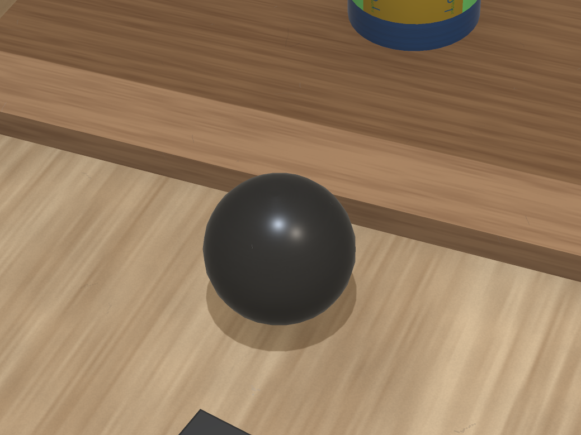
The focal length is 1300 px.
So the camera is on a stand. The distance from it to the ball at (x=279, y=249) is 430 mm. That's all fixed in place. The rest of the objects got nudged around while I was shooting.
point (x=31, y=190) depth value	524 mm
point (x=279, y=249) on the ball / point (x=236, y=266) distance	16 mm
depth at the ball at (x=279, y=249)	430 mm
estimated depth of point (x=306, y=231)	433 mm
